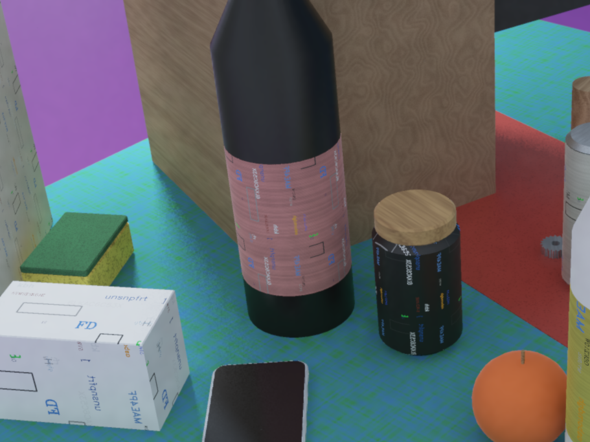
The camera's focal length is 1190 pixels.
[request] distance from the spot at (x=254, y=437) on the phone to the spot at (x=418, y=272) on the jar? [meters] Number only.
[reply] 0.166
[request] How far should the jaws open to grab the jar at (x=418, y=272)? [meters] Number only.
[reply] 0.064
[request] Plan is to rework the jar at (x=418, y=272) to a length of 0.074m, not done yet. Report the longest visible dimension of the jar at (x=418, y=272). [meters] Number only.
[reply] 0.126
